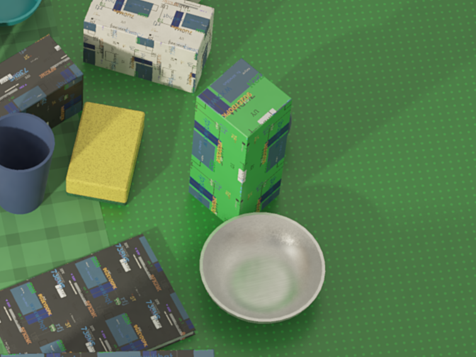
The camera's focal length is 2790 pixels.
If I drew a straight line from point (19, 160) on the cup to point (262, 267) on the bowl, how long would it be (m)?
0.29 m
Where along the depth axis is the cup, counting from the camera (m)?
3.04 m
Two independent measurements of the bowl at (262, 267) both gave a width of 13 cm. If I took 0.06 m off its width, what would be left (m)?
0.07 m
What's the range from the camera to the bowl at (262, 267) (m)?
3.05 m
